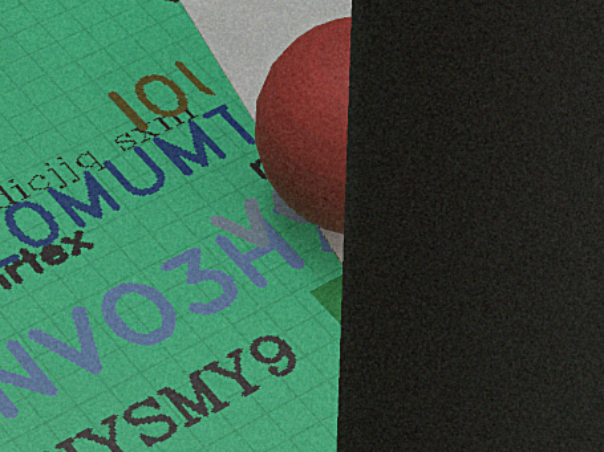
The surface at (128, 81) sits 30.9 inches from the camera.
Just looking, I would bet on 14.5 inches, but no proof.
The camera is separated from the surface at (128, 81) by 30.9 inches.
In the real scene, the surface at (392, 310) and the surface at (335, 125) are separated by 12.4 inches, point to point.
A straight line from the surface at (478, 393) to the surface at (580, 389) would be 0.7 inches long.
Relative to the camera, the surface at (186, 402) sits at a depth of 27.3 inches.
